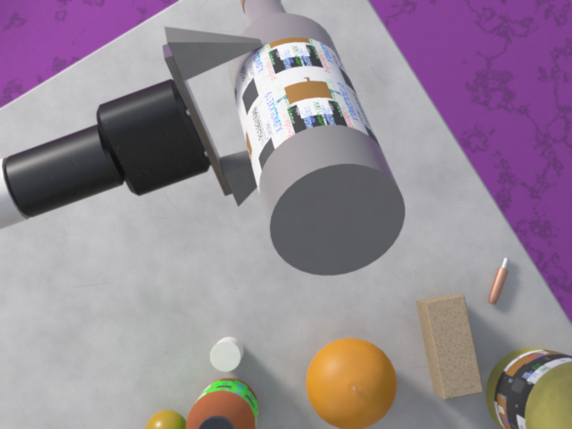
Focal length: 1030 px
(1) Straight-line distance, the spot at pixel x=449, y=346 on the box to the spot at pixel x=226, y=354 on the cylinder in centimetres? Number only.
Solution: 19.4
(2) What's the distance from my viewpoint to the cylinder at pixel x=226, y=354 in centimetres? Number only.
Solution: 89.7
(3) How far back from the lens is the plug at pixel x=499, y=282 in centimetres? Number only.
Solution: 95.3
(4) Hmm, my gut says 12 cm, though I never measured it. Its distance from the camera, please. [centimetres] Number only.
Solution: 95.3
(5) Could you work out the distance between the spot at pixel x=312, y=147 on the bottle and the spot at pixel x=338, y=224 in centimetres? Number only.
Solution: 4.5
